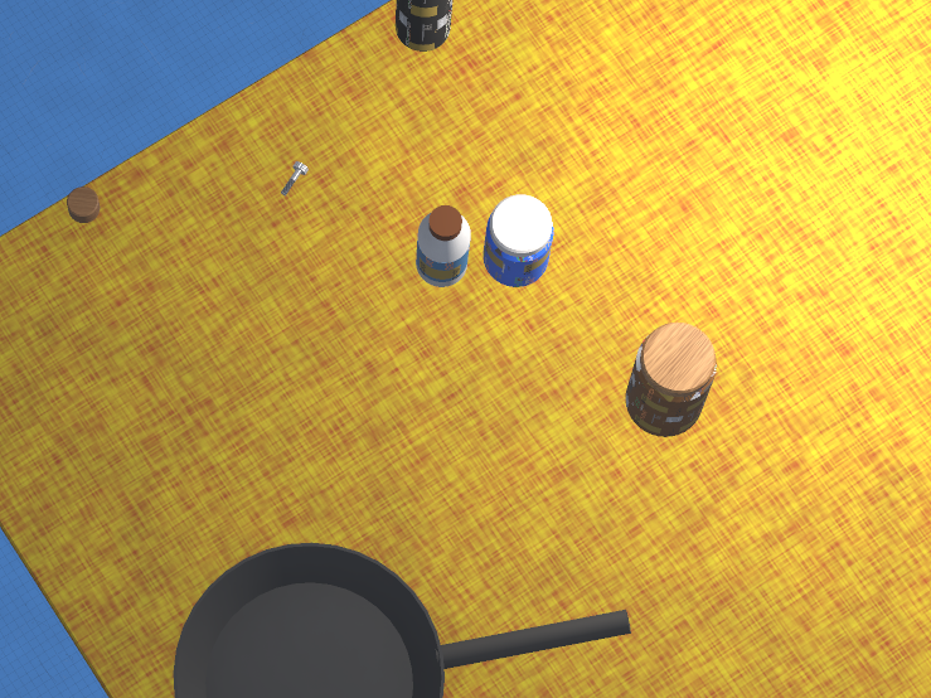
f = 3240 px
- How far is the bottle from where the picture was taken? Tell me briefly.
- The camera is 9.7 feet from the bottle.
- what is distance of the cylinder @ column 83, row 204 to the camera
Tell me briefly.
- The camera is 10 feet from the cylinder @ column 83, row 204.
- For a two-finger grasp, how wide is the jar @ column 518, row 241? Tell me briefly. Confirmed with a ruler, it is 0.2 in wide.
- That 0.2 in doesn't fit this picture. I'd estimate 0.2 feet.
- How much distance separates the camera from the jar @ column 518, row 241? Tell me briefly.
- 9.6 feet or so.
